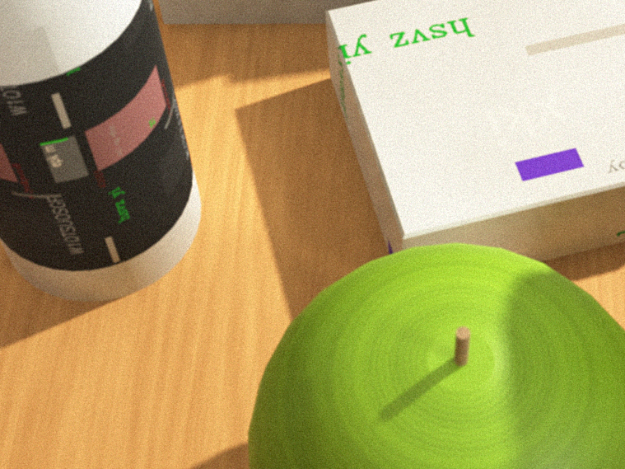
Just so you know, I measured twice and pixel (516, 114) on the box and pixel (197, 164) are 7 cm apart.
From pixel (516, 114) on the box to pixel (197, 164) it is 7 cm.
